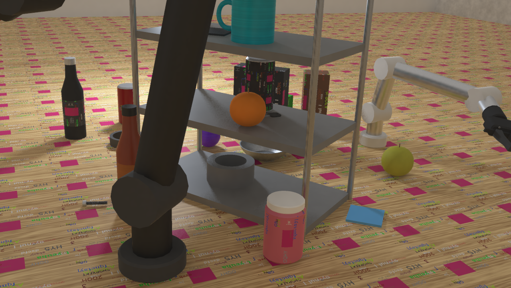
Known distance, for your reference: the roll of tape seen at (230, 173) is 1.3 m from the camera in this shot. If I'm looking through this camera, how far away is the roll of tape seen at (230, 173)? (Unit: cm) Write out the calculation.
Depth = 130.0 cm, as given
No estimate is needed, so the answer is 130.0 cm.
